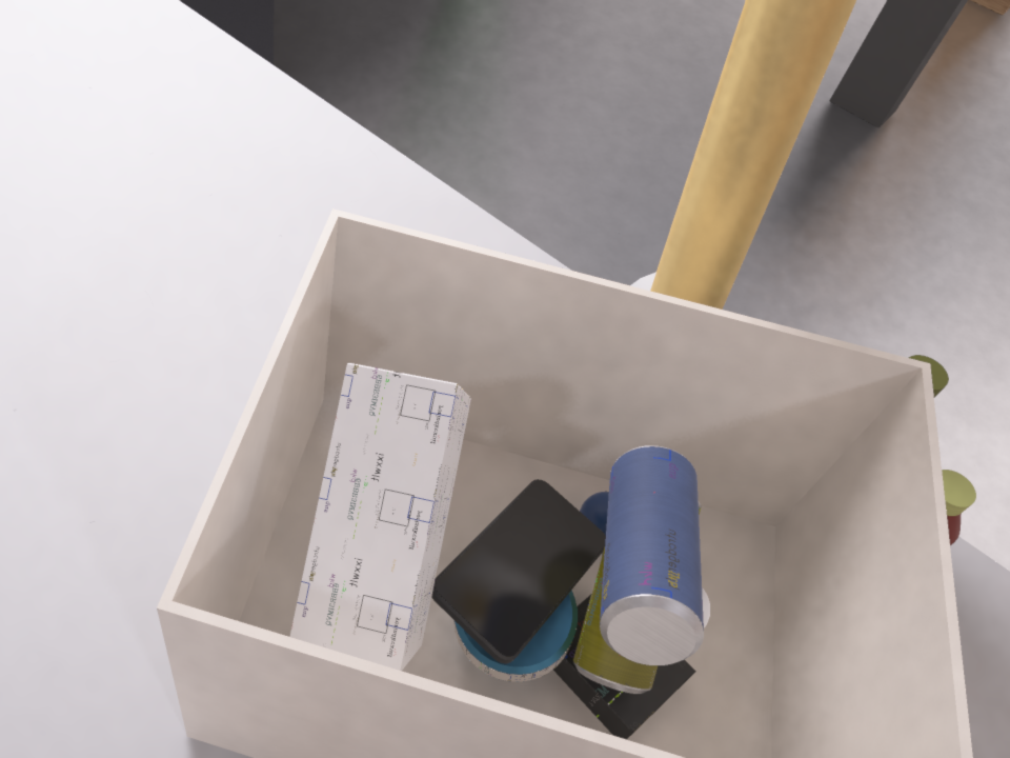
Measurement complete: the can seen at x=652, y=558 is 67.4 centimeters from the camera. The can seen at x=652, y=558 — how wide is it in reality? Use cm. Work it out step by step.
Depth = 67.4 cm (from the question)
Endpoints: (605, 555), (700, 555)
Size in pixels = 700 - 605 = 95 px
Focal length ≈ 950 px
Actual size = depth × size in pixels / focal length = 67.4 × 95 / 950 = 6.7 cm
